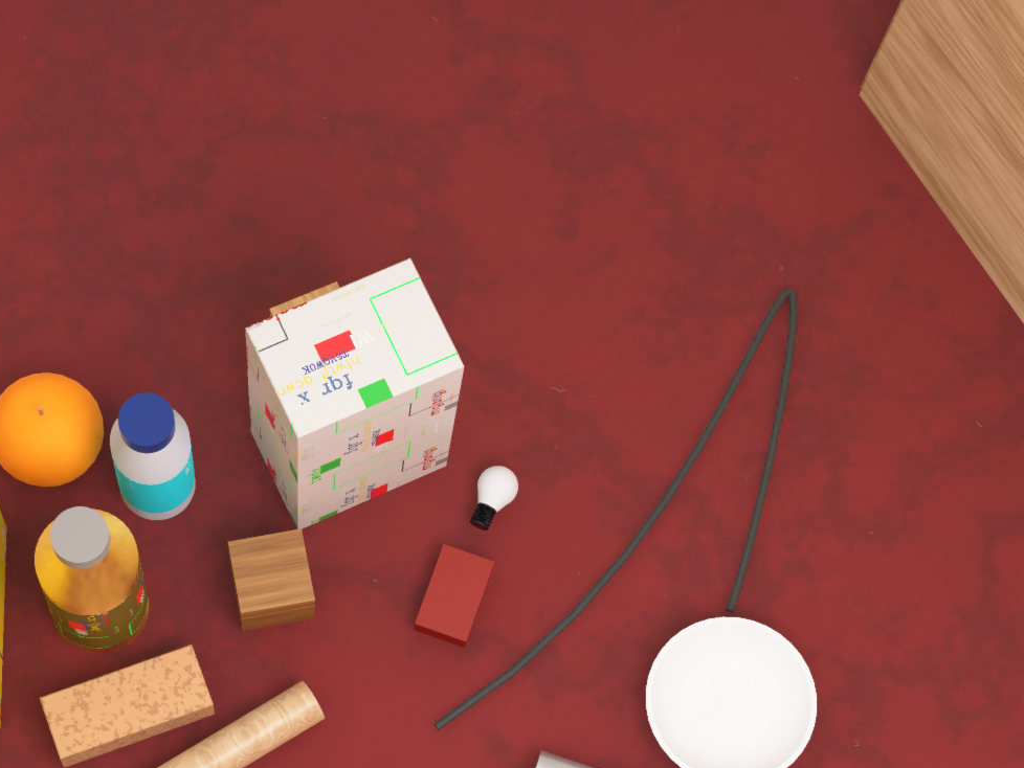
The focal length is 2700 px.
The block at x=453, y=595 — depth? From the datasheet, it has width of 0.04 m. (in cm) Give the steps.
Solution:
True span: about 4.0 cm (as stated)
Opposite edges: (429, 587), (479, 604)
Apparent span = sqrt((479 - 429)^2 + (604 - 587)^2) = 53 px
Distance = focal length * true span / apparent span = 2700 * 4.0 / 53 = 203.8 cm
